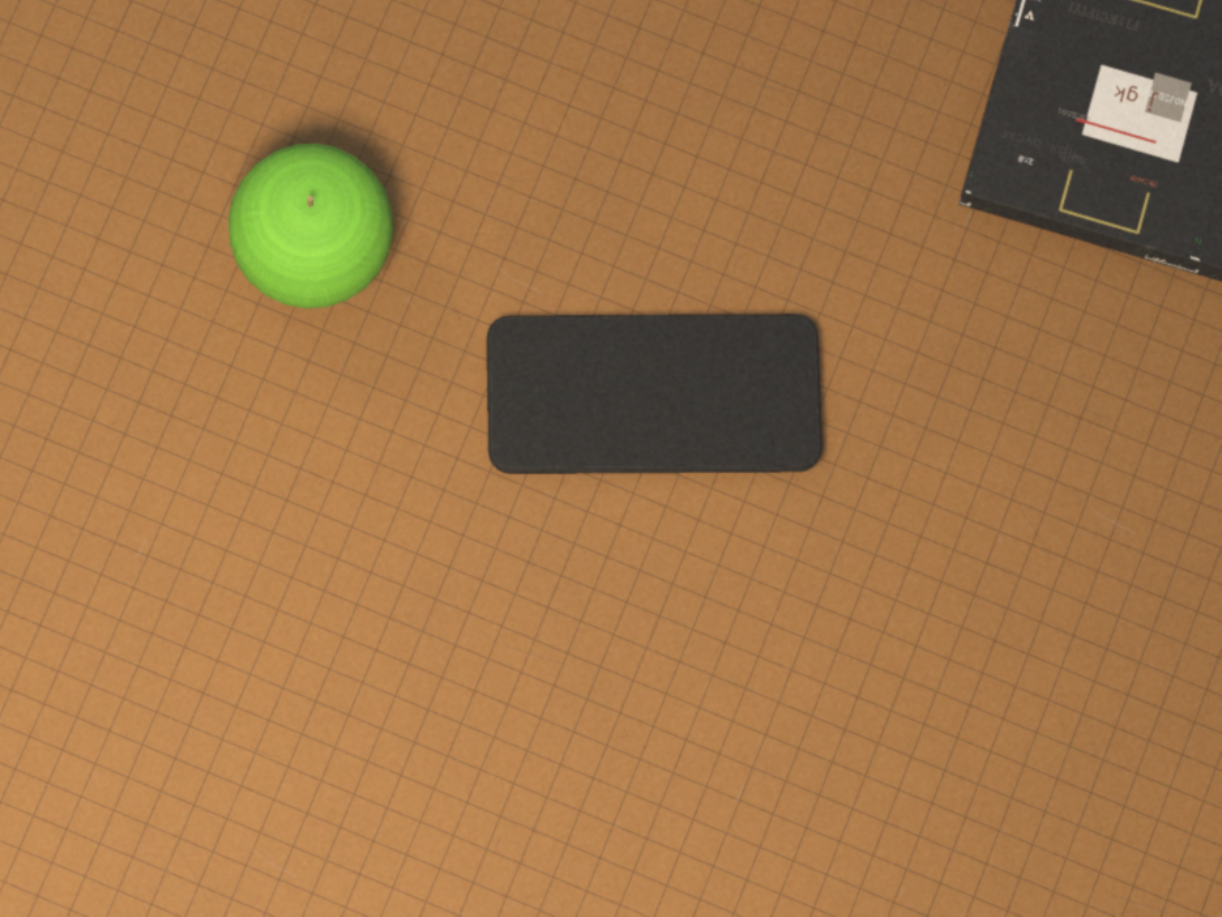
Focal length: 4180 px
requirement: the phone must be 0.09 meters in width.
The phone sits 1.99 meters from the camera.
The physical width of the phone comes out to 0.08 meters.
